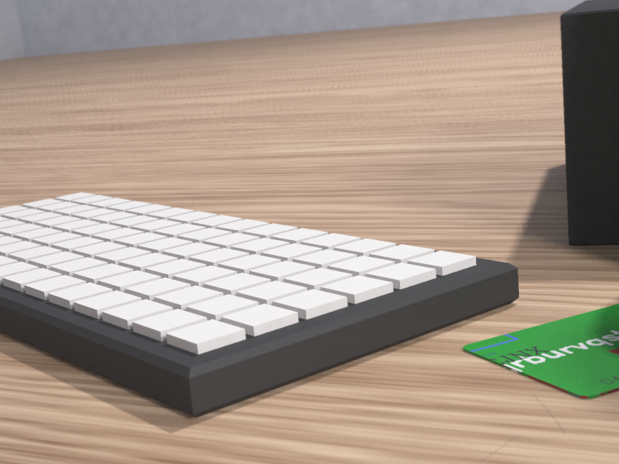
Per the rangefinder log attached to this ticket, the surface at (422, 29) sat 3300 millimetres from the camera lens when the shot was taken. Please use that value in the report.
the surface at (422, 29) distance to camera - 3300 millimetres
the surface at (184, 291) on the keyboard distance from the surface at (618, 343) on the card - 134 millimetres
